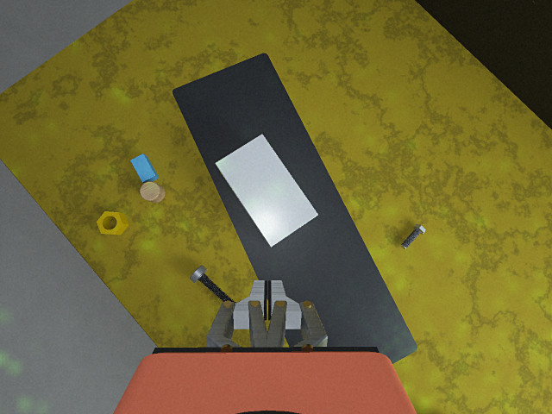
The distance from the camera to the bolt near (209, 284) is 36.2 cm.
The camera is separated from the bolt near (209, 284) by 36.2 cm.
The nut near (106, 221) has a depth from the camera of 37.6 cm.
